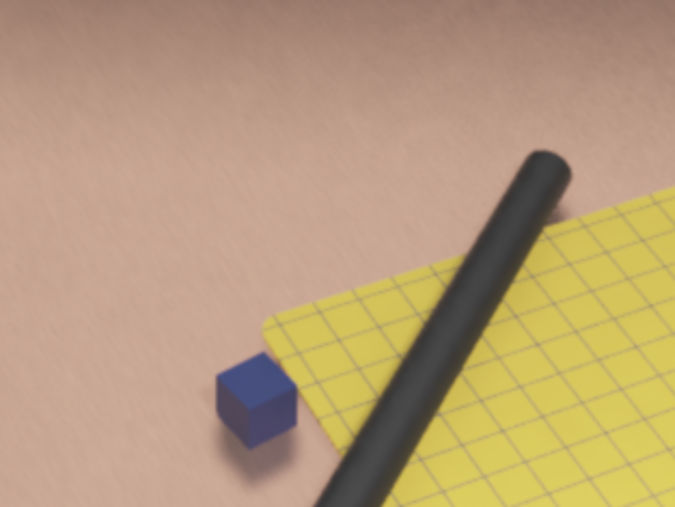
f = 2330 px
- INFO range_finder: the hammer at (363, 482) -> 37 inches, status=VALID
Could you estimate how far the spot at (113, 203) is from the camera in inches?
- 43.2 inches
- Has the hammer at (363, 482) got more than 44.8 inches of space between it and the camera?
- no
